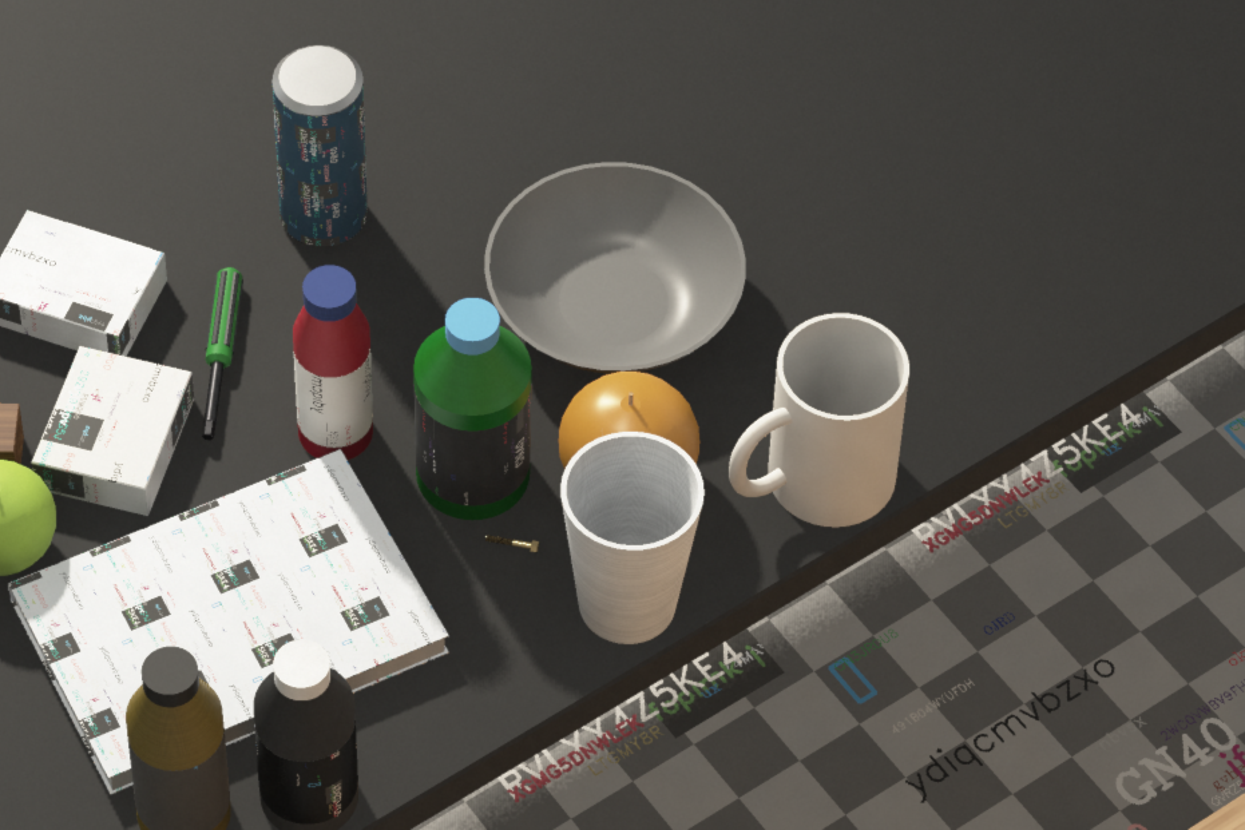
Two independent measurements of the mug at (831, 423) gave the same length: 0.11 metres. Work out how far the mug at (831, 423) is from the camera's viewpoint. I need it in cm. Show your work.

Actual span = 11.0 cm (given)
Opposite edges: (795, 515), (874, 321)
Span in pixels = sqrt((874 - 795)**2 + (515 - 321)**2) = 209 px
Focal length ~ 4640 px
Distance = focal length * actual span / span in pixels = 4640 * 11.0 / 209 = 244.2 cm
